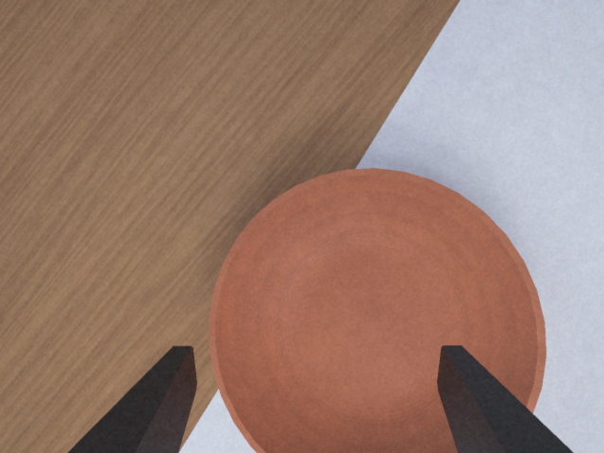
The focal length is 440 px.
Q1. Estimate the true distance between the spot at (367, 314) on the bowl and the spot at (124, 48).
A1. 209 mm

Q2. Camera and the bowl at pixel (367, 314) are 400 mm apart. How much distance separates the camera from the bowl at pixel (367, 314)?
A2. 400 mm

